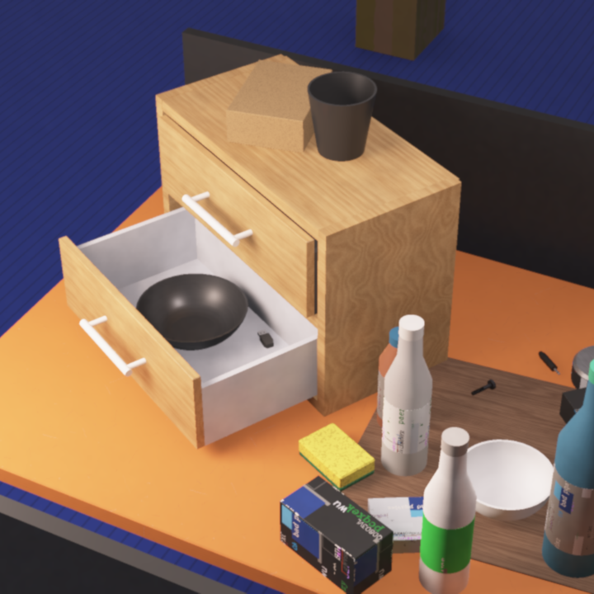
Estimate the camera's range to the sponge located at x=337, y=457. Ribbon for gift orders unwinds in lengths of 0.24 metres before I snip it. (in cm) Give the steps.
True span ≈ 6.3 cm
Edge pixels: (320, 474), (352, 439)
Apparent span = √((352 - 320)² + (474 - 439)²) = 47 px
Focal length ≈ 1450 px
Distance from the camera = focal length × true span / apparent span = 1450 × 6.3 / 47 = 194.4 cm
